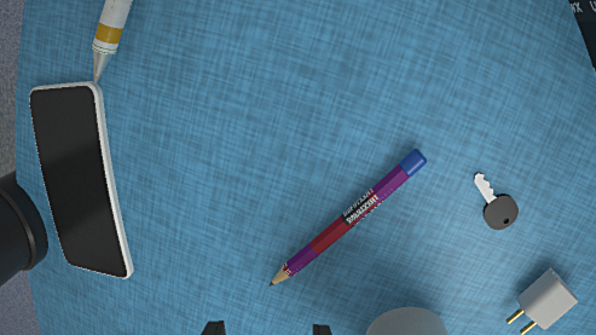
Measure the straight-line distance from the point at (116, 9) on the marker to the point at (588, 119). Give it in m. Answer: 0.284 meters
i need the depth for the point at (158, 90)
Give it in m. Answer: 0.214 meters
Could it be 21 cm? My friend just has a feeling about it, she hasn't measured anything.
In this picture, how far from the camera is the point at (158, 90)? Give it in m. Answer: 0.214 meters
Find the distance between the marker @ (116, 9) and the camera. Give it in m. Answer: 0.186 meters
